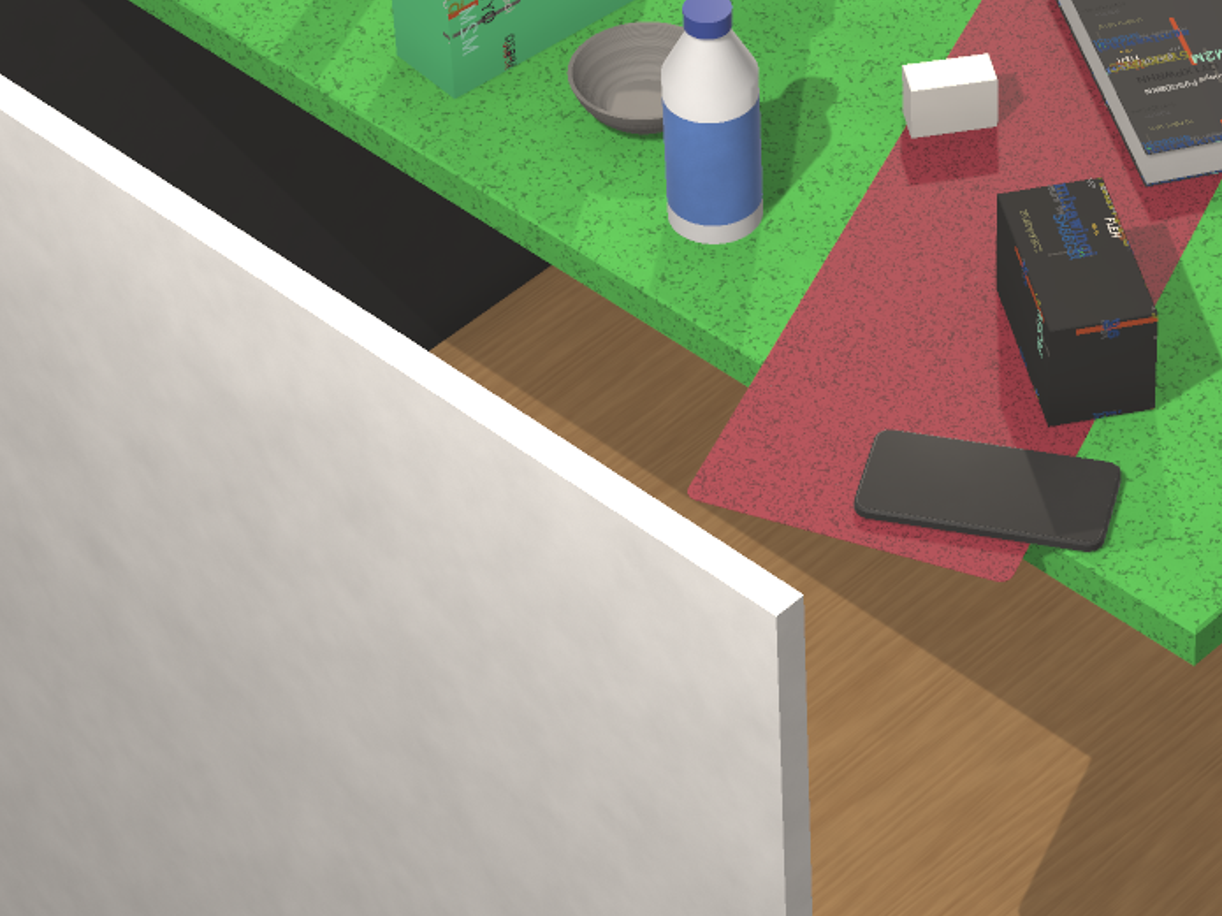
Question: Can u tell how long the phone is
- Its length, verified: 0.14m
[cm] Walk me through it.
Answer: Physical size = 14.0 cm (given)
There's nothing to calculate: the length is 14.0 cm.
